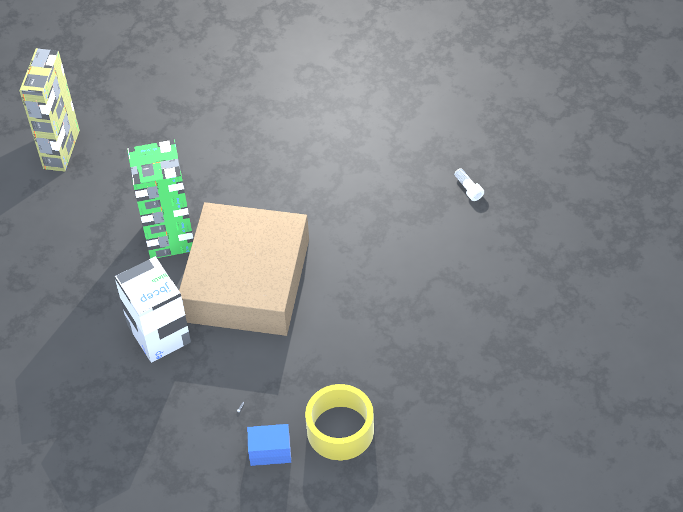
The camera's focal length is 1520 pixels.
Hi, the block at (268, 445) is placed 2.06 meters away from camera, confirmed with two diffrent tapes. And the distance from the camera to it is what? 2.06 meters
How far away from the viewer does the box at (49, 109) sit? 2.29 meters
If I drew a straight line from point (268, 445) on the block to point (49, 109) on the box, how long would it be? 0.63 meters
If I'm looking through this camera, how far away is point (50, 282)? 2.28 meters
